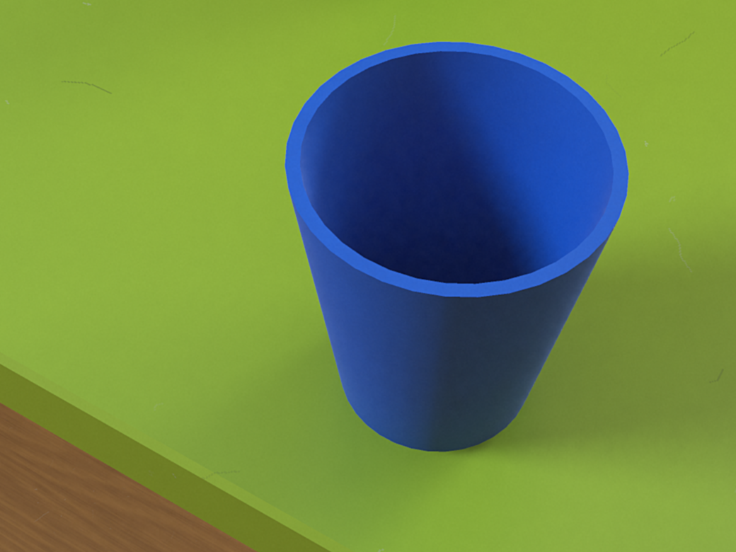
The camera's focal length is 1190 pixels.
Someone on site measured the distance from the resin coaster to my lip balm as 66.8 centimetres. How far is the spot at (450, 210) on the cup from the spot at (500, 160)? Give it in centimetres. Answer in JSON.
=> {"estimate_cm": 2.2}
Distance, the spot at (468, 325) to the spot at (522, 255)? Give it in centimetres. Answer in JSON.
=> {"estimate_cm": 6.3}
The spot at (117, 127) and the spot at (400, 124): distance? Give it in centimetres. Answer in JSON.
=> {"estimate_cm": 11.5}
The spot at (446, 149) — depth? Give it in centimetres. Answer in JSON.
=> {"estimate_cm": 27.7}
